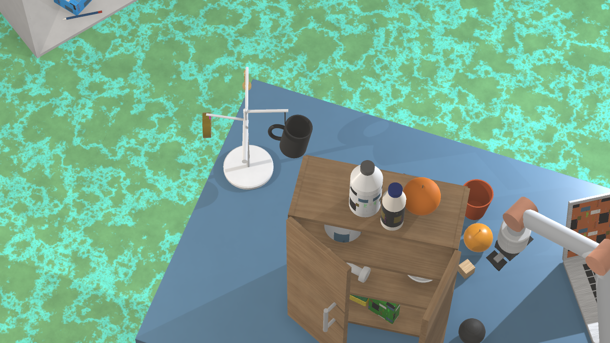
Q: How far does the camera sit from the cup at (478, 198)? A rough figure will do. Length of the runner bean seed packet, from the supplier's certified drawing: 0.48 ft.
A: 13 ft
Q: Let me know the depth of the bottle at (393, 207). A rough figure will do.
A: 11 ft
